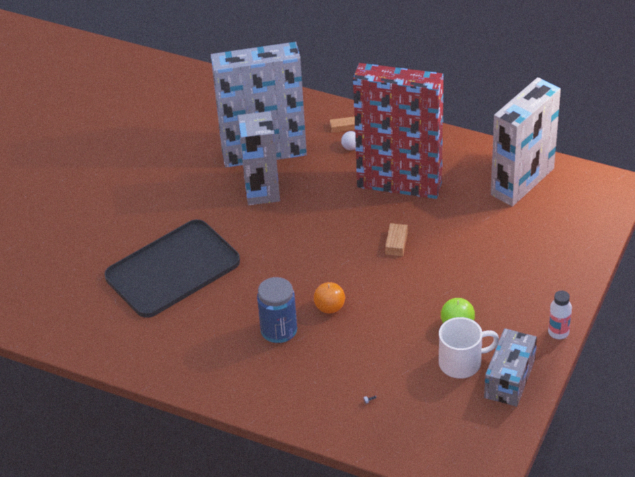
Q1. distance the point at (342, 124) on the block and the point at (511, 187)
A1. That's roughly 0.45 m.

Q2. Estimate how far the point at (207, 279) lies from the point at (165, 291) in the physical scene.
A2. They're about 0.09 m apart.

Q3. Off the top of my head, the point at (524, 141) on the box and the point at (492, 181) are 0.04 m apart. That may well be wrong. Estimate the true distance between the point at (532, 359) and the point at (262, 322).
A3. Roughly 0.54 m.

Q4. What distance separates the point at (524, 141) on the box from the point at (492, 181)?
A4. They're about 0.14 m apart.

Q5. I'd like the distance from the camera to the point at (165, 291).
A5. About 3.41 m from the camera.

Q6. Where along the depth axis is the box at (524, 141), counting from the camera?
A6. That's 3.44 m.

